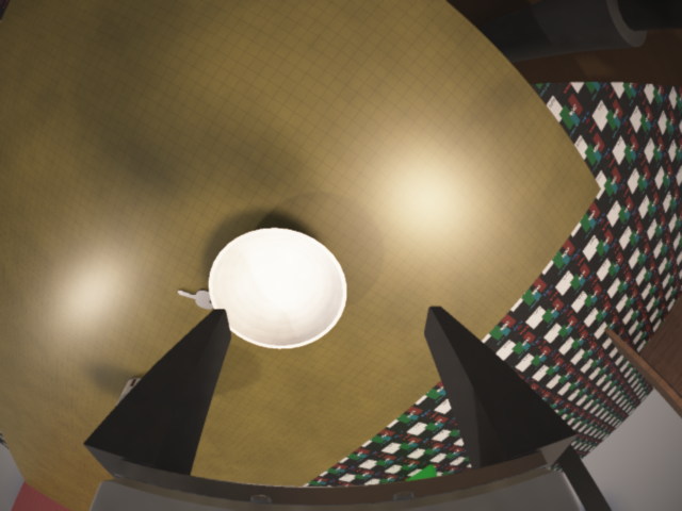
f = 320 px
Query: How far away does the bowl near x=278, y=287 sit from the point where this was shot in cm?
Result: 28.8 cm
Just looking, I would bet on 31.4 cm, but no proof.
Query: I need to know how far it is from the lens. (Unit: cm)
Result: 28.8 cm
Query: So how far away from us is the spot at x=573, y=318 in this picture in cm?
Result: 137 cm
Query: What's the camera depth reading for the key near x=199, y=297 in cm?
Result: 28.5 cm
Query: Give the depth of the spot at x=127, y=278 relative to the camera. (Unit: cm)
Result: 27.3 cm
